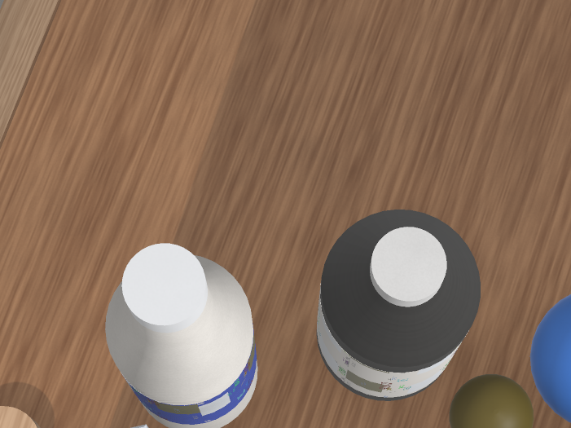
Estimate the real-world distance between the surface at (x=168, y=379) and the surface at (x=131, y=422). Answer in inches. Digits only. 6.1
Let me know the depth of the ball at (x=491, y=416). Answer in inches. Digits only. 32.7
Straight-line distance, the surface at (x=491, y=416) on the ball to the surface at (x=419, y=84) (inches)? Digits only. 7
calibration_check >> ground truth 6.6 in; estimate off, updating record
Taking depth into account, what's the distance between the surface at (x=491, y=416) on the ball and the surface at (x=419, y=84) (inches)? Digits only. 6.6
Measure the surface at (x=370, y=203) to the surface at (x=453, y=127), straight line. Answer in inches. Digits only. 2.1
